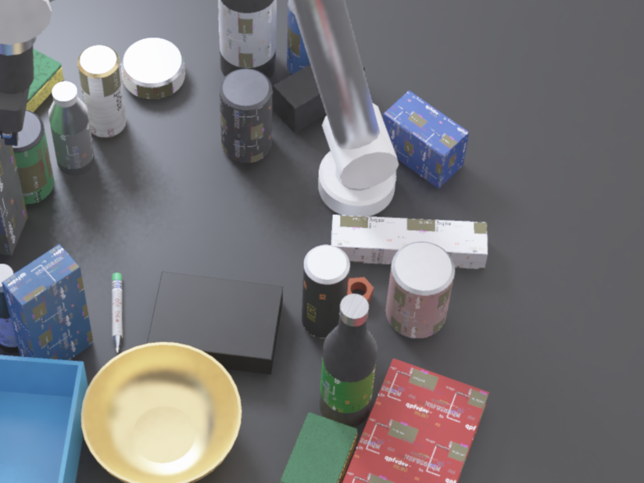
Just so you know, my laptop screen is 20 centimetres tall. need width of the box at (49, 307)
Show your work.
Depth ≈ 181.5 cm
Edges: (10, 315), (85, 296)
Size in the image = √((85 - 10)² + (315 - 296)²) = 77 px
Focal length ≈ 1590 px
Real size = depth · size in the image / focal length = 181.5 · 77 / 1590 = 8.8 cm
